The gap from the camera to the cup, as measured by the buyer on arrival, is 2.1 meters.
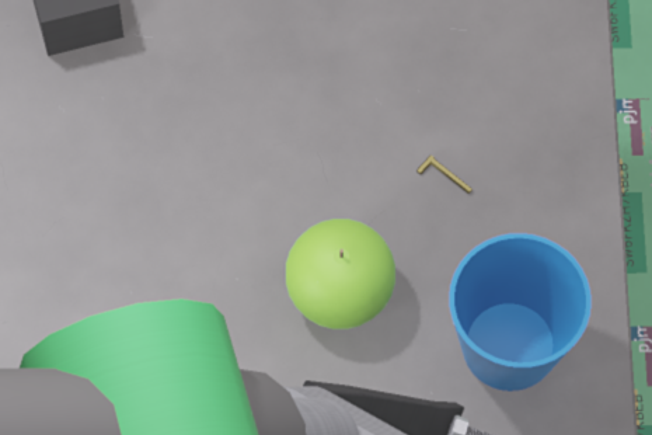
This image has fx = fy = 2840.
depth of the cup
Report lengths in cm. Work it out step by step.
Distance ≈ 210.0 cm (as stated)
No estimate is needed, so the answer is 210.0 cm.
